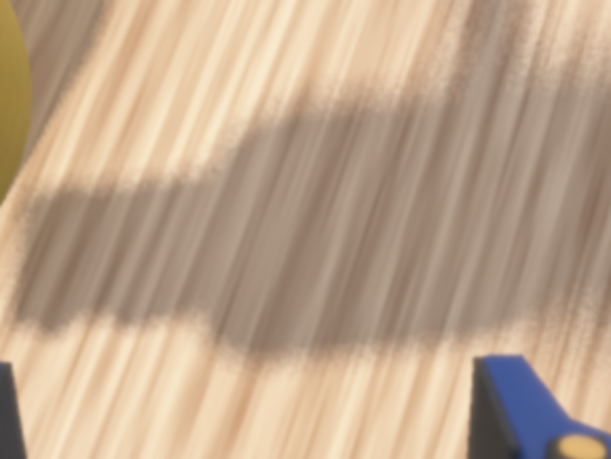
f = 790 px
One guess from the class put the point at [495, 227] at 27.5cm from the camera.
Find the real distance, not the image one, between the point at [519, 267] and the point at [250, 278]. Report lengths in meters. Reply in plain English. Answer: In the real scene, the point at [519, 267] and the point at [250, 278] are separated by 0.06 m, point to point.
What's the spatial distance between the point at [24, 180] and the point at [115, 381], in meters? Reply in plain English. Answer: A straight line from the point at [24, 180] to the point at [115, 381] would be 0.046 m long.
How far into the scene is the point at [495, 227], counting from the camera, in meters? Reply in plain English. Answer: Along the camera's viewing axis, the point at [495, 227] is 0.177 m out.
